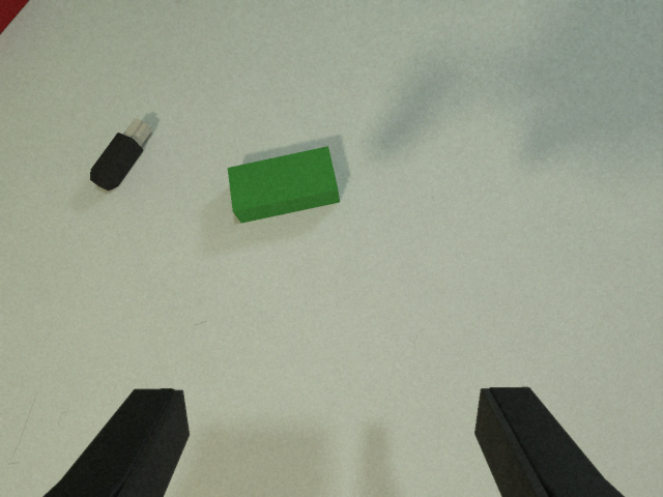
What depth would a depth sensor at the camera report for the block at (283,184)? 25.3 cm
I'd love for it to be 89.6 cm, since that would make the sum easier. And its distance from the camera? 25.3 cm
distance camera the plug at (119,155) 27.4 cm
